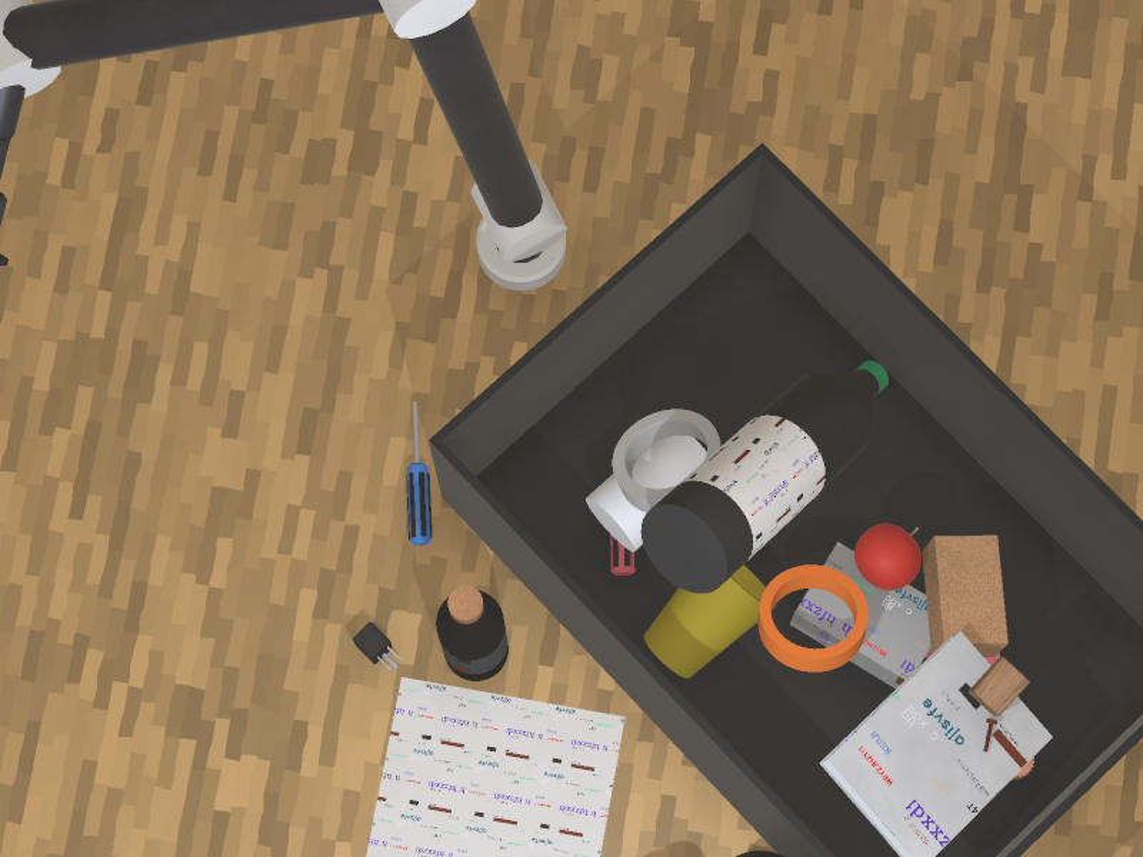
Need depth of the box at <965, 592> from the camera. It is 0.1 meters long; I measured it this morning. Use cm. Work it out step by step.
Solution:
Actual size: about 10.0 cm (from the question)
Edges: (959, 536), (969, 640)
Size in the image = sqrt((969 - 959)^2 + (640 - 536)^2) = 104 px
Focal length: about 2780 px
Depth = focal length * actual size / size in the image = 2780 * 10.0 / 104 = 267.3 cm
